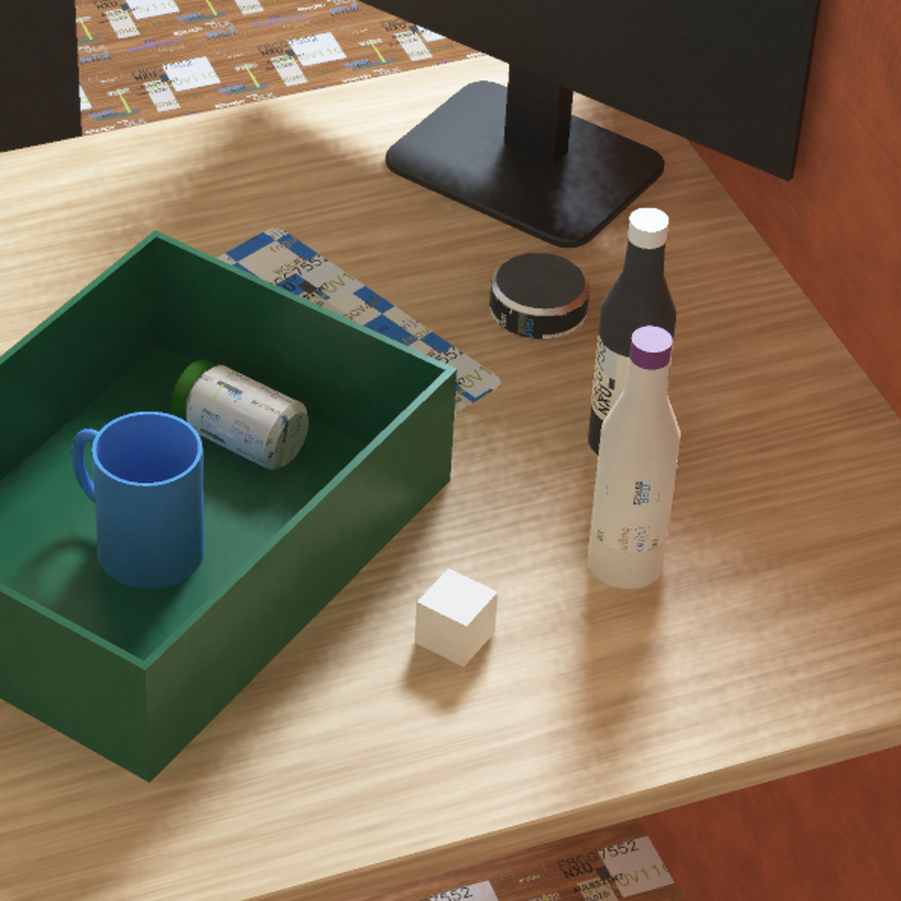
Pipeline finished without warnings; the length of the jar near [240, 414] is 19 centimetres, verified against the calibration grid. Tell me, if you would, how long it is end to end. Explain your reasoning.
True size ≈ 19.0 cm, as given
Answer: 19.0 cm
